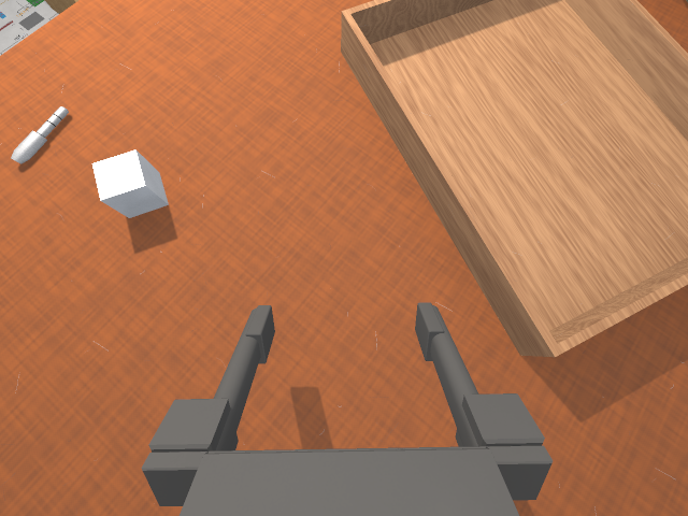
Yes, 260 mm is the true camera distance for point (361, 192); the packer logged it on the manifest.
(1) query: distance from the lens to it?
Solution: 260 mm
